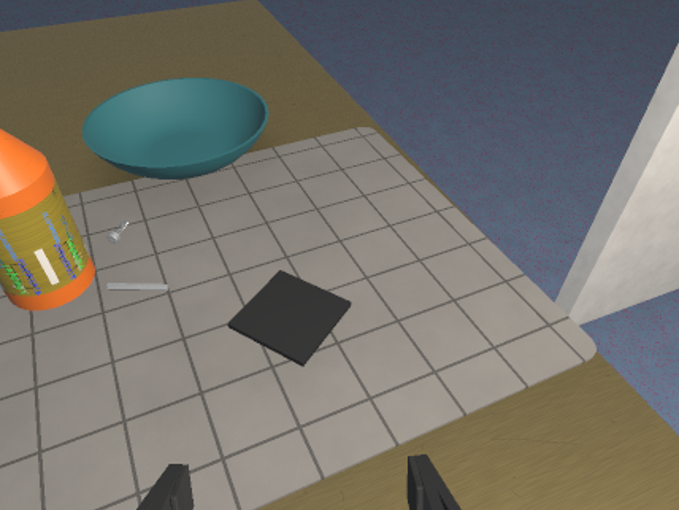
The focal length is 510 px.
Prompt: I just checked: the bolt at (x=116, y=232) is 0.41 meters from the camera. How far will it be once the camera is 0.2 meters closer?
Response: 0.21 meters

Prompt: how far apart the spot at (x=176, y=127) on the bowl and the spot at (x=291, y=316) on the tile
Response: 0.294 meters

